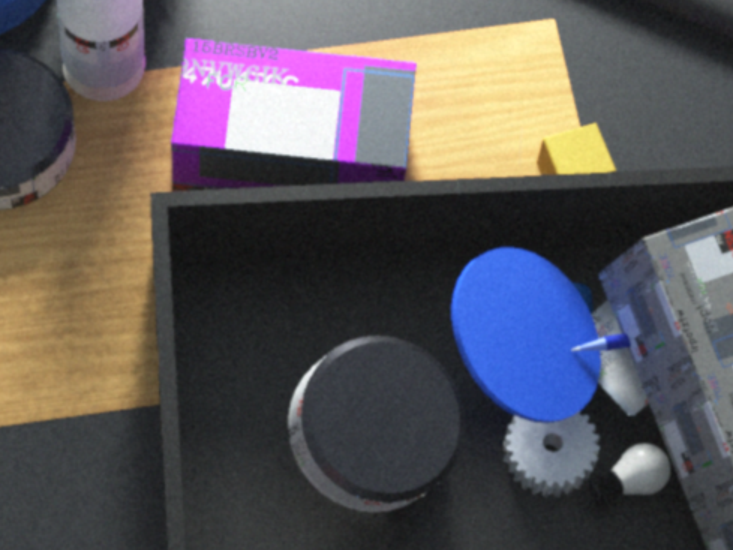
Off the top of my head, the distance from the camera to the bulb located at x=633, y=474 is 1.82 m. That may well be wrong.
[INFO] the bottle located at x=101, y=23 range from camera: 1.39 m
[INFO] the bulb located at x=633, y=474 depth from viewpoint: 1.35 m
